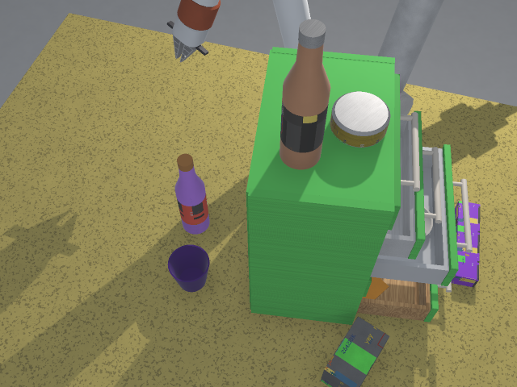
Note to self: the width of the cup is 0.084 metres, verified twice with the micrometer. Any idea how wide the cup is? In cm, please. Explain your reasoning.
Physical size = 8.4 cm (your figure)
So the width is 8.4 cm.
